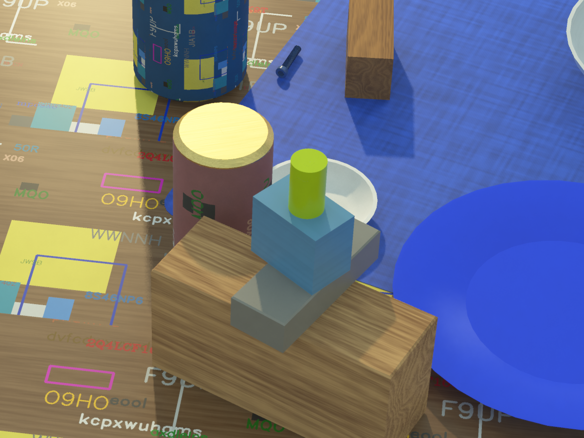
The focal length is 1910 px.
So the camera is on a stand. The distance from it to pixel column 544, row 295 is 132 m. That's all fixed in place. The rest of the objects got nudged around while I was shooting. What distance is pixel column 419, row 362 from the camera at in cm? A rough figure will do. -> Around 118 cm.
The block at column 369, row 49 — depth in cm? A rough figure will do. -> Around 145 cm.
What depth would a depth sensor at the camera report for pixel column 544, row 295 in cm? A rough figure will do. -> That 132 m doesn't fit this picture. I'd estimate 132 cm.
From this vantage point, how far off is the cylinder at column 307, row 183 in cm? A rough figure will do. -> Around 112 cm.
